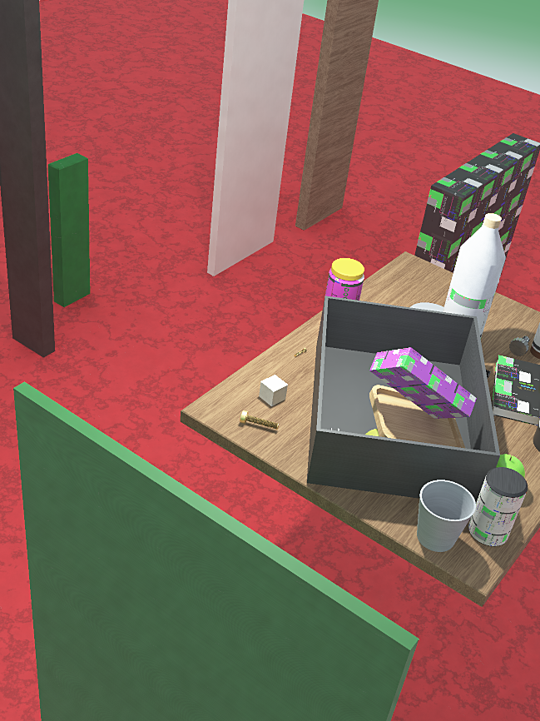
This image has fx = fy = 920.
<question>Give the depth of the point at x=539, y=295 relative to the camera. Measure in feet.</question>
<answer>The camera is 12.8 ft from the point at x=539, y=295.</answer>
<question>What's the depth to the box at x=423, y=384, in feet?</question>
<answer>Maybe 5 ft.</answer>
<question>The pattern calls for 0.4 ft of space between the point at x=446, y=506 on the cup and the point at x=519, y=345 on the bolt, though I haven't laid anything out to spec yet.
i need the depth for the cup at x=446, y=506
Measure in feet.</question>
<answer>That's 4.9 ft.</answer>
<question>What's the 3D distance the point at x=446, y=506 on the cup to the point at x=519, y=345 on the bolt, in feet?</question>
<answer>About 1.8 ft.</answer>
